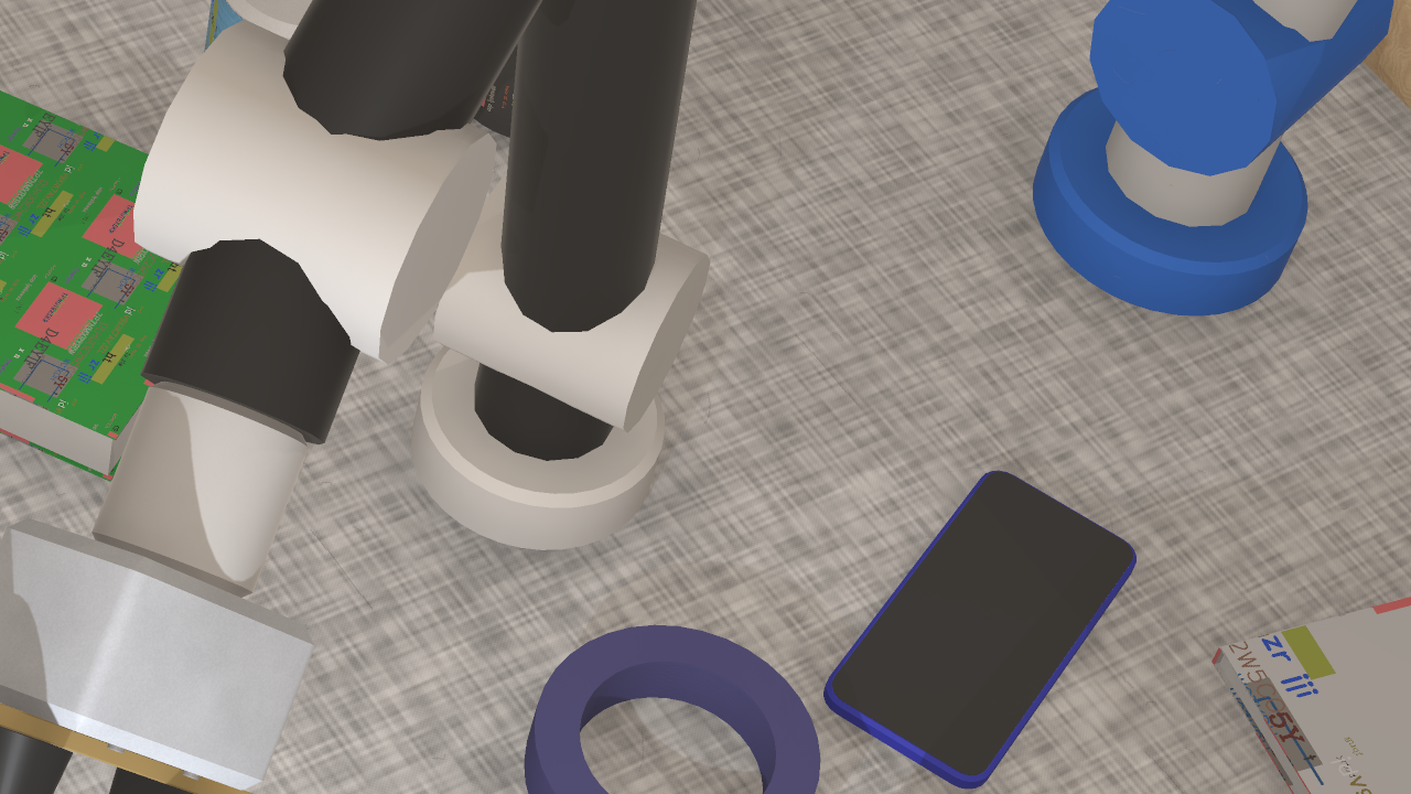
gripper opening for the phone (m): 0.07
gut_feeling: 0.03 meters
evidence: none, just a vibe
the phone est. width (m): 0.07
